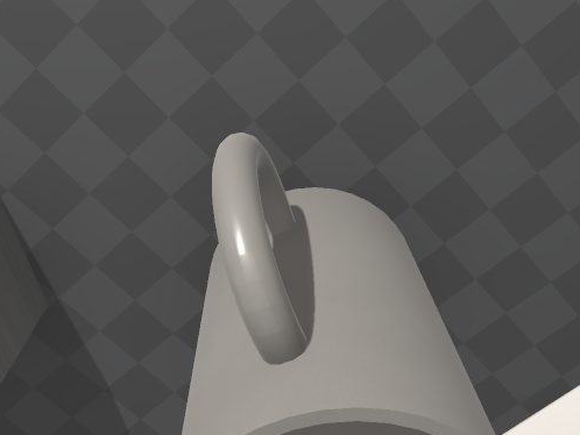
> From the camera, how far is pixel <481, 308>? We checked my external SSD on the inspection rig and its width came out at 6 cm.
23.7 cm from the camera.
